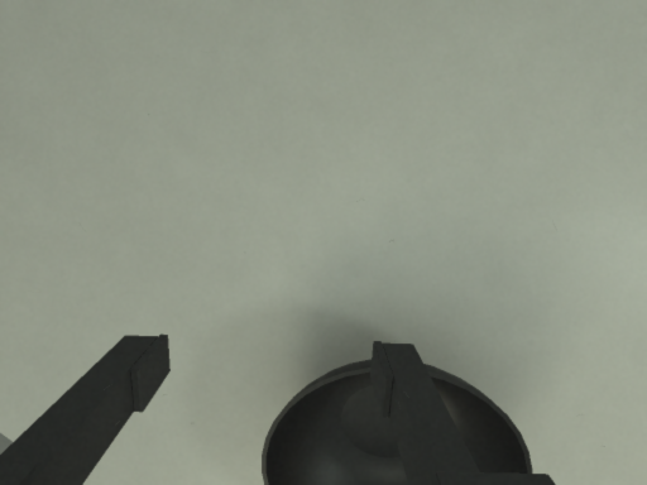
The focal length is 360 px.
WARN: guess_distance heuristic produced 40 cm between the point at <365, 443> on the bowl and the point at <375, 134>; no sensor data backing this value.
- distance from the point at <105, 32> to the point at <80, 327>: 21.5 cm
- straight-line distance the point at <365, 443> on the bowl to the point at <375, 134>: 23.5 cm
